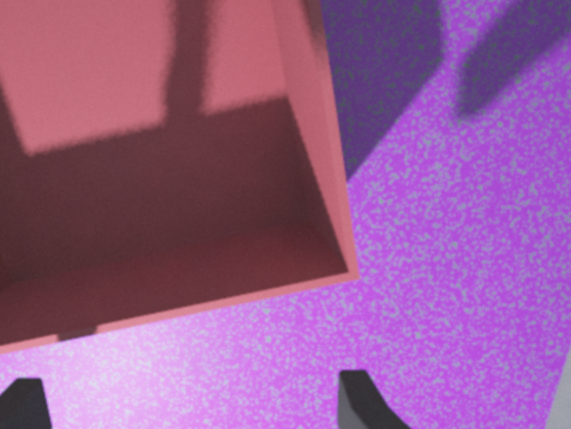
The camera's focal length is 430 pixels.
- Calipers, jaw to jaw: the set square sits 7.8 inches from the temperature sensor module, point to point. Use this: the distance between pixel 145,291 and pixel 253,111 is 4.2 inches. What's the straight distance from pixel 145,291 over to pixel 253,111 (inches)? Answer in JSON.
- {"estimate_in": 4.2}
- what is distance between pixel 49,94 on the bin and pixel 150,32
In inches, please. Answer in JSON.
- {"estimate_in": 2.3}
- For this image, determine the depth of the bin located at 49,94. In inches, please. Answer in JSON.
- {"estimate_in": 8.3}
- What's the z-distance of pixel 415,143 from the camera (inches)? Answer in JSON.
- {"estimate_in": 9.6}
